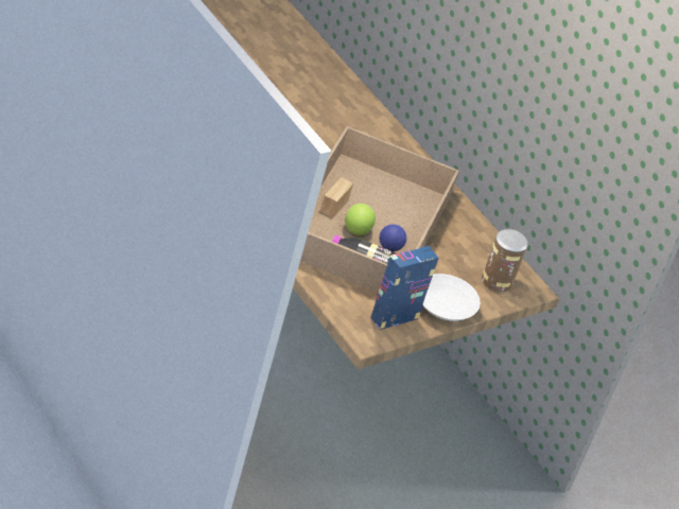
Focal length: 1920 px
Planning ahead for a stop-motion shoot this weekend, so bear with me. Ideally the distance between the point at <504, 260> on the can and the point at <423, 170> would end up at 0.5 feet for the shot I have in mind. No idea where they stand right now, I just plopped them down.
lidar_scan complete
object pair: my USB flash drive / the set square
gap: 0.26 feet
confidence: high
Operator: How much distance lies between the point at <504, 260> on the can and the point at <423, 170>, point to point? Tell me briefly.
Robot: 1.1 feet
